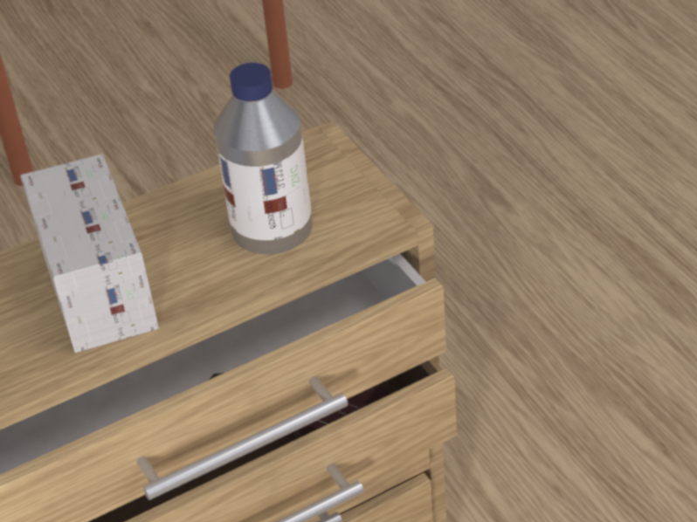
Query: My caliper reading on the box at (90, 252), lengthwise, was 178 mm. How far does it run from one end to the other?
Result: The overall length of the box at (90, 252) works out to 178 mm.
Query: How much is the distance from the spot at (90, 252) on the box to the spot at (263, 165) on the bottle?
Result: Taking depth into account, the spot at (90, 252) on the box and the spot at (263, 165) on the bottle are 179 mm apart.
